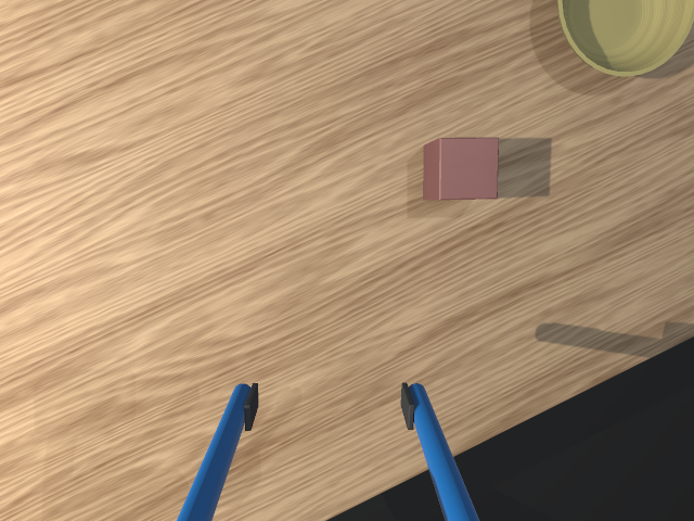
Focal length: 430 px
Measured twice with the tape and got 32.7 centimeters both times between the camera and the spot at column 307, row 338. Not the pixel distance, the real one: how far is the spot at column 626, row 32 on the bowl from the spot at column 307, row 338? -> 32.6 centimeters.
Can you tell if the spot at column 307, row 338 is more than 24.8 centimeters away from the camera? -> Yes.
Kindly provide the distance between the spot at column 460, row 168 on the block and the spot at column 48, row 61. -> 27.9 centimeters.
